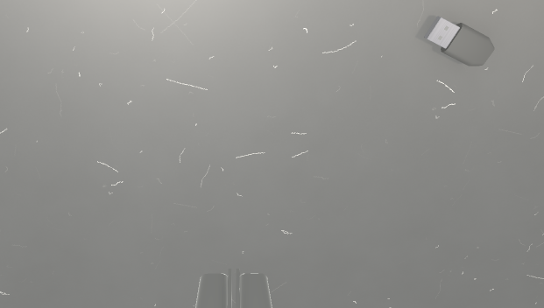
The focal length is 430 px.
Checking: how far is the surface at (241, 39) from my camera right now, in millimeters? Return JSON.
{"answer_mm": 219}
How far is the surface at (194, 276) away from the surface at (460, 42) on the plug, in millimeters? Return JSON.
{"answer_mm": 213}
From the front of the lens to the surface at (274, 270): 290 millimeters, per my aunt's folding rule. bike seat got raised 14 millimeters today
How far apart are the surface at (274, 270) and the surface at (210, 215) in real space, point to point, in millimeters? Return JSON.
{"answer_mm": 61}
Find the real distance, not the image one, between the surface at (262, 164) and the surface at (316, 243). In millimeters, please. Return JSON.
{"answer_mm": 69}
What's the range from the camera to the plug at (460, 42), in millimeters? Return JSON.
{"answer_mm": 222}
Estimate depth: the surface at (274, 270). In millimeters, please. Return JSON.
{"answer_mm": 290}
